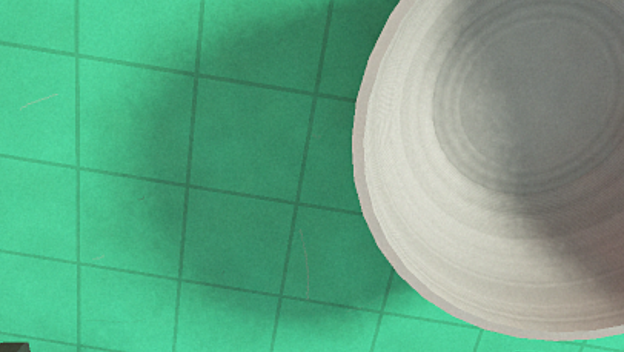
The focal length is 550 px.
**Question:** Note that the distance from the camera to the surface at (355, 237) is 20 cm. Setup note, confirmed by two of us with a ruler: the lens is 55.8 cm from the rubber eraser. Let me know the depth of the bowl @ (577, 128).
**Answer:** around 18.1 cm

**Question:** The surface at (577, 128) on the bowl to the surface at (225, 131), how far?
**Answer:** around 11.4 cm

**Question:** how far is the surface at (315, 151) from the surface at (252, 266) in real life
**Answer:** around 5.1 cm

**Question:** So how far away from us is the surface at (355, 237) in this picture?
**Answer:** 20 cm

